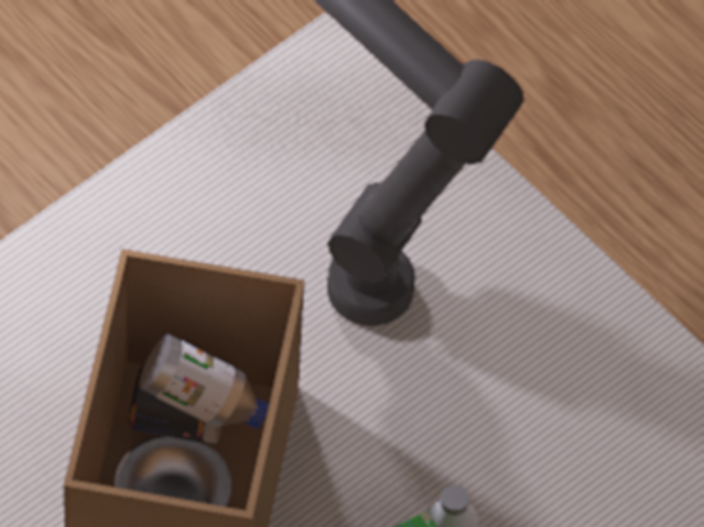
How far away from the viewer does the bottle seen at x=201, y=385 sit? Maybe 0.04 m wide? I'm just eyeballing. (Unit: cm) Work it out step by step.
Actual size ≈ 6.0 cm
Edges: (194, 413), (219, 362)
Apparent size = √((219 − 194)² + (413 − 362)²) = 57 px
Focal length ≈ 4980 px
Depth = focal length × actual size / apparent size = 4980 × 6.0 / 57 = 524.2 cm
